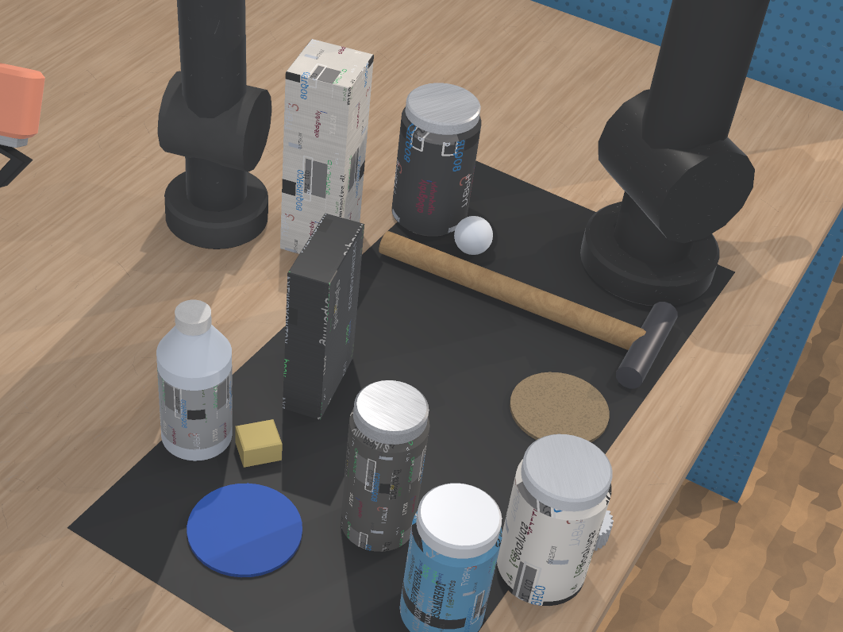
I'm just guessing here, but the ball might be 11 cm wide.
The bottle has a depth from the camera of 109.3 cm.
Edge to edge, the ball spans 4 cm.
